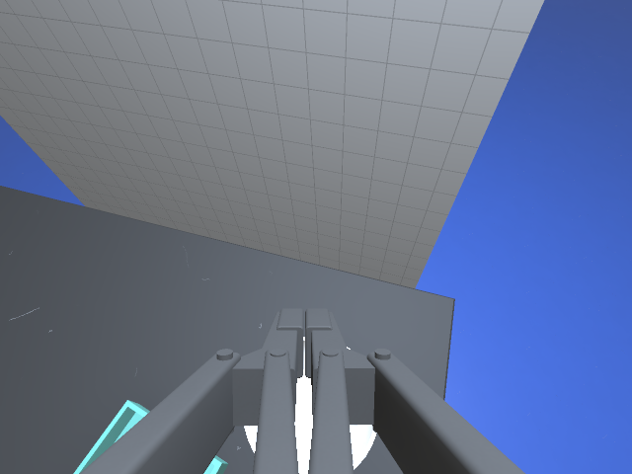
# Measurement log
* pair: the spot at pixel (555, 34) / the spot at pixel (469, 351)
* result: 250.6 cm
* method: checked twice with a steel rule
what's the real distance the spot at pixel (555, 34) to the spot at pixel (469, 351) 250.6 cm.
